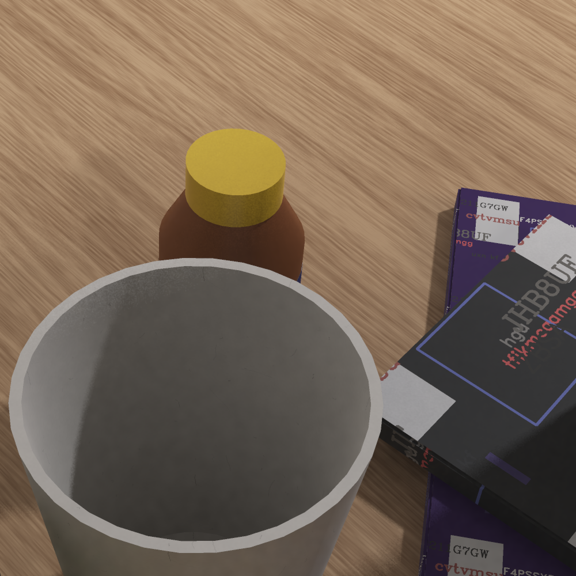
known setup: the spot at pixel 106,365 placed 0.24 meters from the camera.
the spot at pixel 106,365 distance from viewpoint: 0.24 meters.
